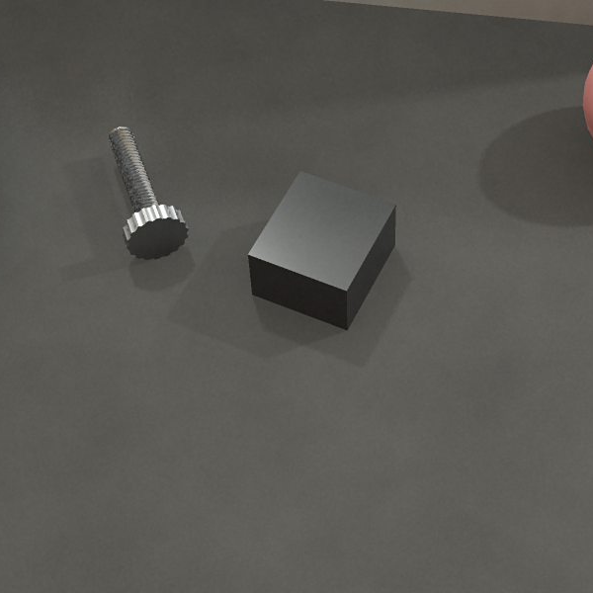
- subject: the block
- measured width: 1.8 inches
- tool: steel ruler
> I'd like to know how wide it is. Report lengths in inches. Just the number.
1.8
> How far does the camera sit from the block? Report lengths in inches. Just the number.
21.8
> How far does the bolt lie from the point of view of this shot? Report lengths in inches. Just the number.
22.2
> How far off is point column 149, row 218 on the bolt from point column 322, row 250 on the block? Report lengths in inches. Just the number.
2.6
